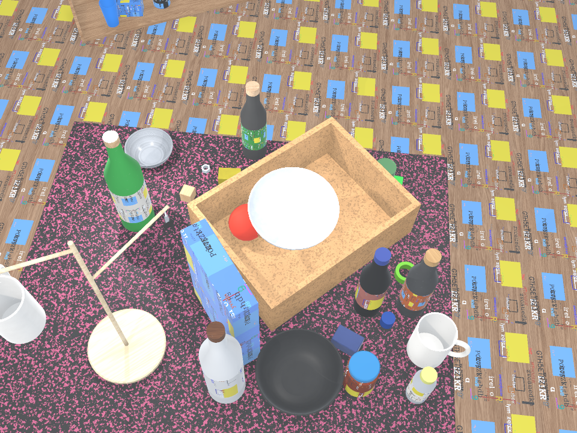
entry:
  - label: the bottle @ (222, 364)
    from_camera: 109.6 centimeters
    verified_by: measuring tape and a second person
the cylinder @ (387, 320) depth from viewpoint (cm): 134.1
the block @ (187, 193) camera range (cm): 148.2
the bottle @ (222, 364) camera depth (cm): 109.6
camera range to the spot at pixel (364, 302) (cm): 131.3
